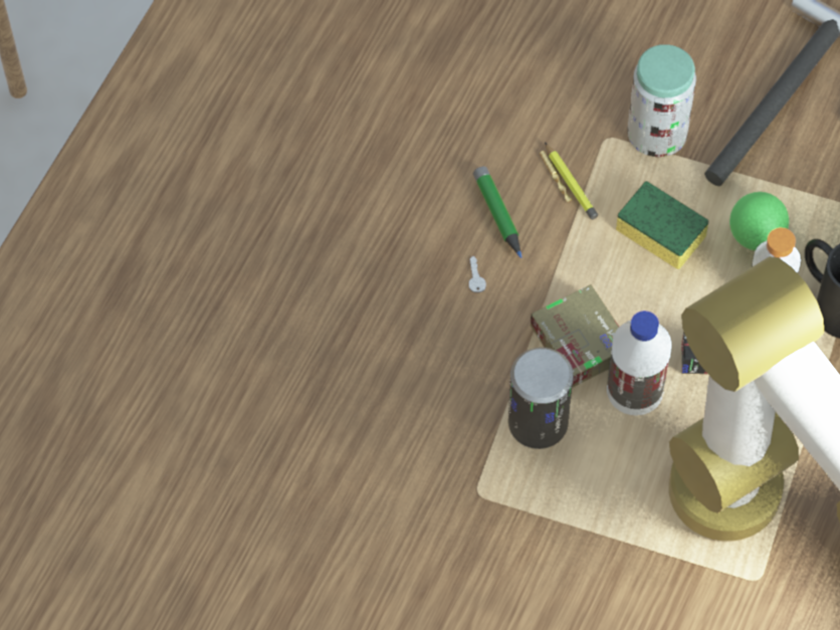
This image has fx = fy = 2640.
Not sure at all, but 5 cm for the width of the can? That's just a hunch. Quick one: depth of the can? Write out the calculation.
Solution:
Actual size ≈ 6.4 cm
Edge pixels: (510, 396), (570, 399)
Apparent size = √((570 - 510)² + (399 - 396)²) = 60 px
Distance from the camera = focal length × actual size / apparent size = 2640 × 6.4 / 60 = 281.6 cm
